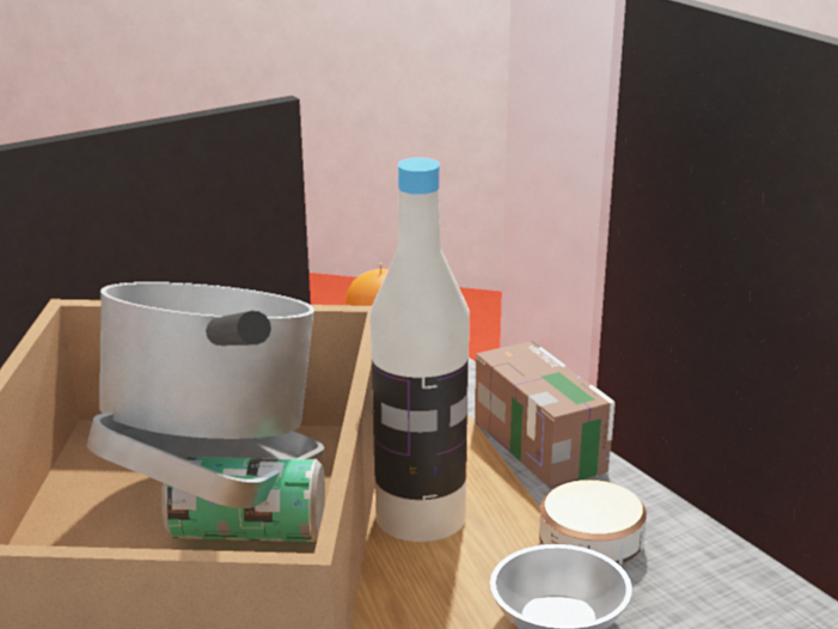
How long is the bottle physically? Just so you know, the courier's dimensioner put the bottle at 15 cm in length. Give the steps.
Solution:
True size = 15.0 cm (as stated)
Answer: 15.0 cm
